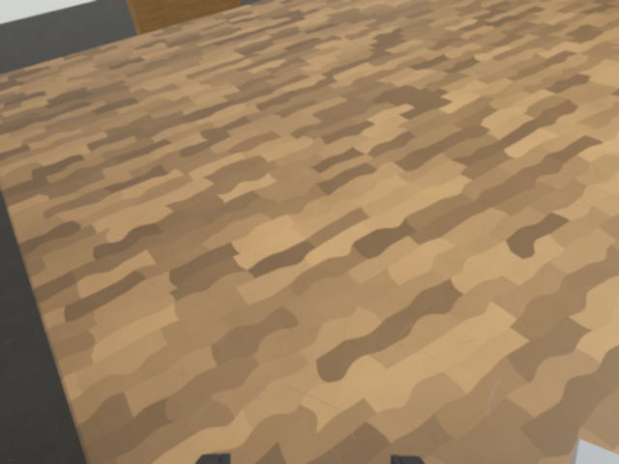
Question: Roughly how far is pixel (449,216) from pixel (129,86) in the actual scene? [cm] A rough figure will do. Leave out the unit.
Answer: 43

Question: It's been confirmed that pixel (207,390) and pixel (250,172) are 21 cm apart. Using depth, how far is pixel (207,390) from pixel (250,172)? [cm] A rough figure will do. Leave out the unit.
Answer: 21

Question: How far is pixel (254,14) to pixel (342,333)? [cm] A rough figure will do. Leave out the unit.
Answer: 63

